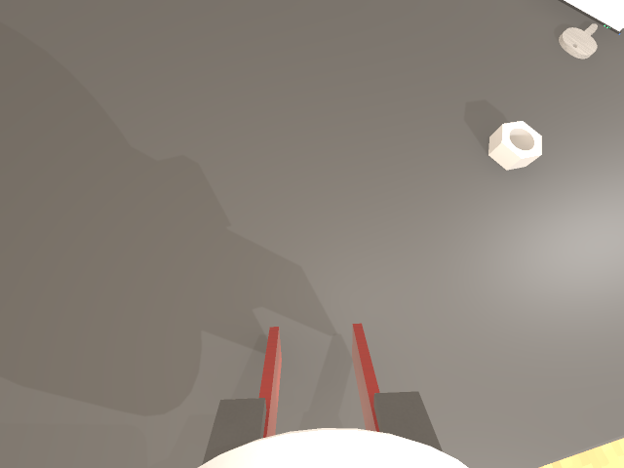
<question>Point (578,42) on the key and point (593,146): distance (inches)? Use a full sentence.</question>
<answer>A straight line from point (578,42) on the key to point (593,146) would be 3.8 inches long.</answer>
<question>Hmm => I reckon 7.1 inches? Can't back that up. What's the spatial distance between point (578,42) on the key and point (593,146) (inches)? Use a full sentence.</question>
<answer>The 3D distance between point (578,42) on the key and point (593,146) comes to 3.8 inches.</answer>
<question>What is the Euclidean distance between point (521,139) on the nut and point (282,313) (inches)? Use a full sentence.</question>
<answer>A string stretched from point (521,139) on the nut to point (282,313) would measure 7.3 inches.</answer>
